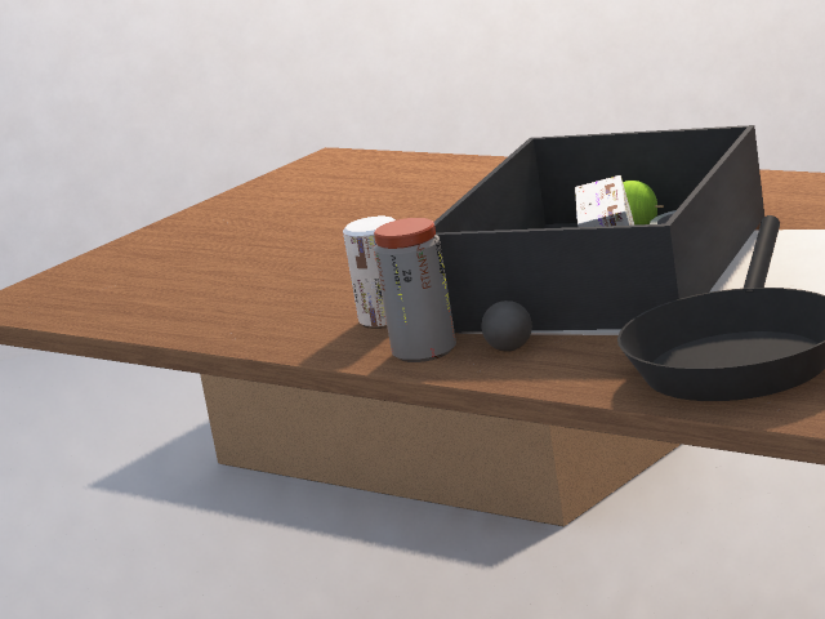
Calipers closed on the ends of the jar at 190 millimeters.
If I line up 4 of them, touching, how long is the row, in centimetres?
It works out to 76 cm.
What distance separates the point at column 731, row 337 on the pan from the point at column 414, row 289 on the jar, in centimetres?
I get 42 cm.
